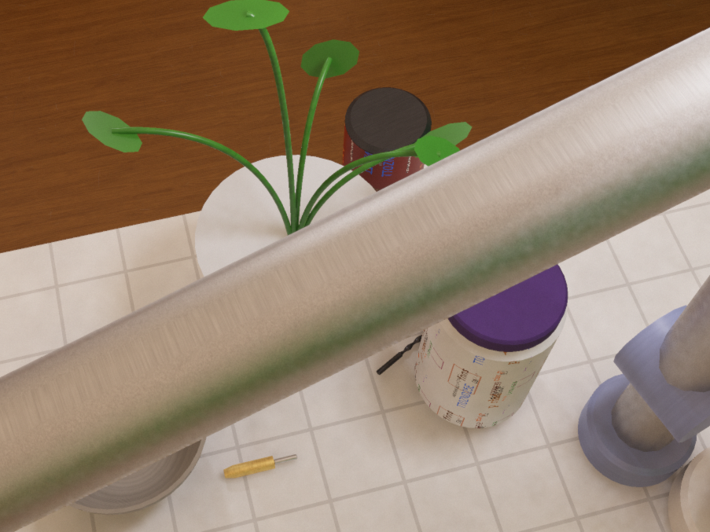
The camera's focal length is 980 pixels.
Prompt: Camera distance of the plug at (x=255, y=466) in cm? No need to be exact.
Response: 73 centimetres

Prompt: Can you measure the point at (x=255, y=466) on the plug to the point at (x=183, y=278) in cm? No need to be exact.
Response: 18 centimetres

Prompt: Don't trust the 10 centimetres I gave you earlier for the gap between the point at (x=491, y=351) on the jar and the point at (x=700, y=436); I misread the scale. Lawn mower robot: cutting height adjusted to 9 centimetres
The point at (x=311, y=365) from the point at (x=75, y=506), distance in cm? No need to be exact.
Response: 42 centimetres

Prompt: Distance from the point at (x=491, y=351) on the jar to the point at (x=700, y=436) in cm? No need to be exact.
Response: 23 centimetres

